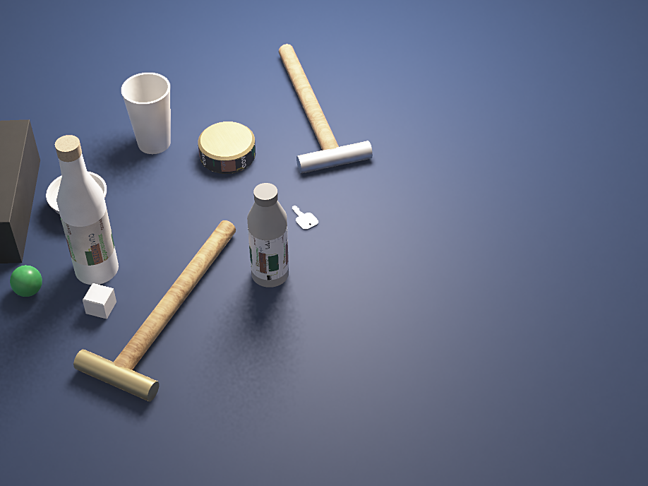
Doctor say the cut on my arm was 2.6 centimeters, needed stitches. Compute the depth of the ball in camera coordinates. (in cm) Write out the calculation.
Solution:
Real size ≈ 4.1 cm
Endpoints: (10, 281), (42, 281)
Size in the image = 42 - 10 = 32 px
Focal length ≈ 1080 px
Depth = focal length · real size / size in the image = 1080 · 4.1 / 32 = 138.4 cm
